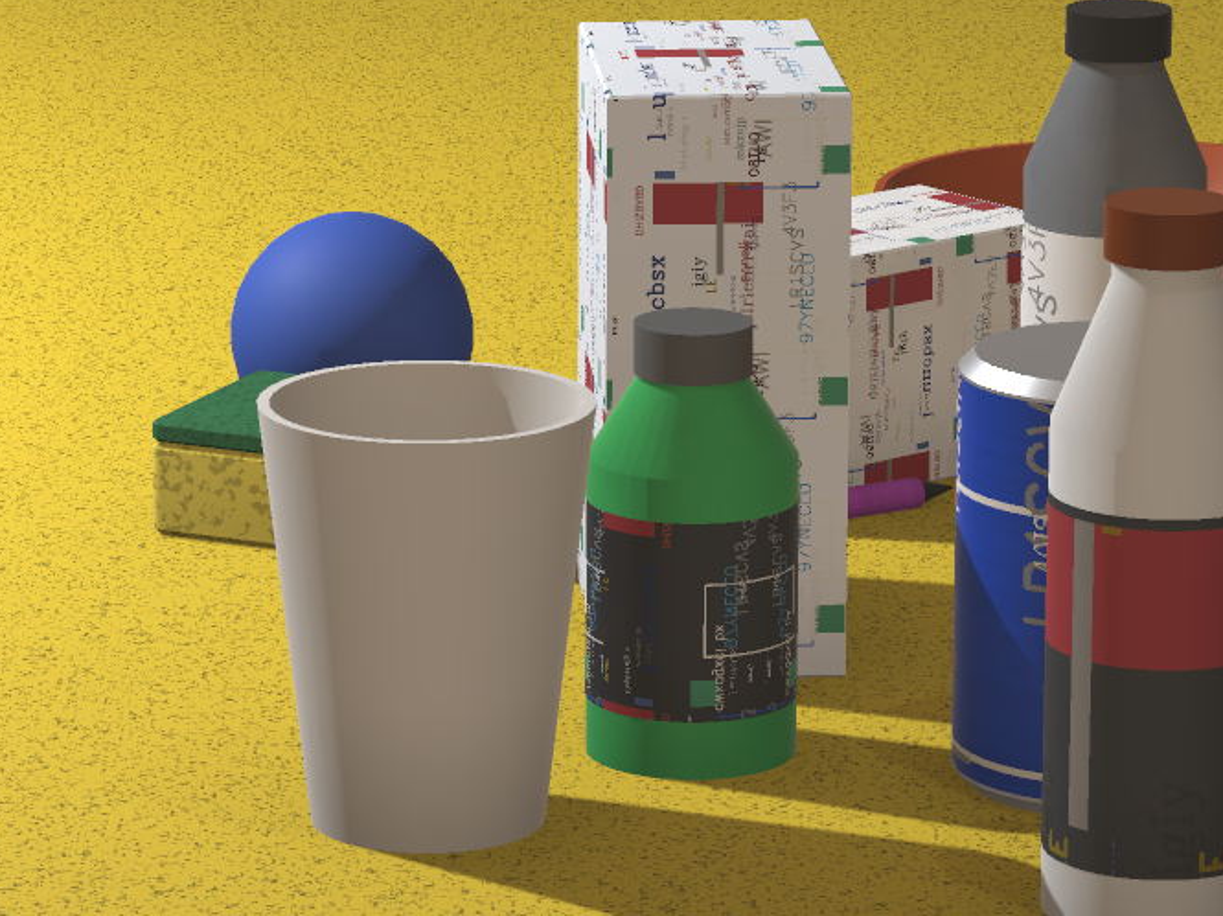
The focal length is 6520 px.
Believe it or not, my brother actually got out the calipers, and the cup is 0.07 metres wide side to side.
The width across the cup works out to 0.07 metres.
